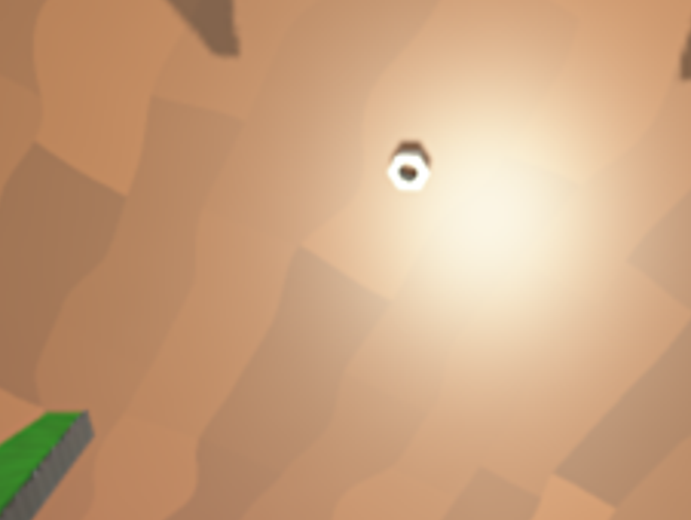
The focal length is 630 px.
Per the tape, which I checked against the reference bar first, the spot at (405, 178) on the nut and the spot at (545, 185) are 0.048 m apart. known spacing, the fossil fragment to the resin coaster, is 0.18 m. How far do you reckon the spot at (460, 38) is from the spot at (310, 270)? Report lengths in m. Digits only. 0.104
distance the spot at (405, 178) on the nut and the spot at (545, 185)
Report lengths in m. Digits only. 0.048
